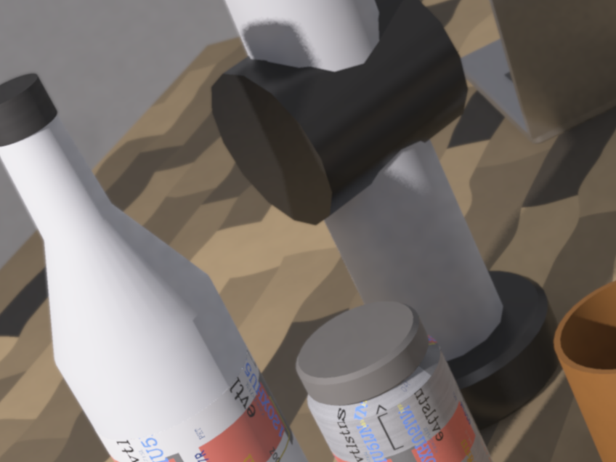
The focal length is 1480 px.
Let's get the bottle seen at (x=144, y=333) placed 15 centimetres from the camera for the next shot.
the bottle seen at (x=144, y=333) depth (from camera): 61 centimetres
